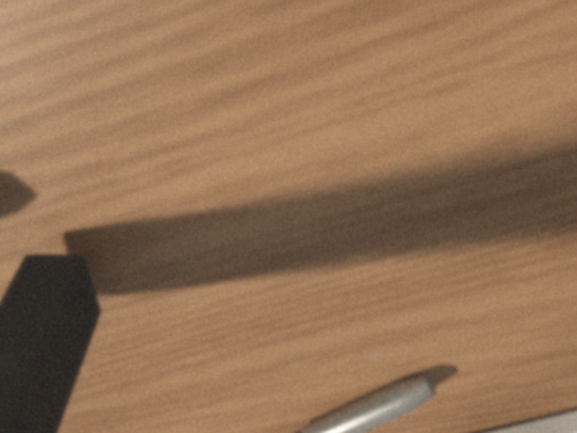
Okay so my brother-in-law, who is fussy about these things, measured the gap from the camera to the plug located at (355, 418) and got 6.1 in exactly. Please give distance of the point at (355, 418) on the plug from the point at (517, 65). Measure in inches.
3.8 in

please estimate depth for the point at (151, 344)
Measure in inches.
5.9 in

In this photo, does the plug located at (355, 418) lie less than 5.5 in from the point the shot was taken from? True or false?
False

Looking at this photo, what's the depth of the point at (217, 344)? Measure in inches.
5.9 in

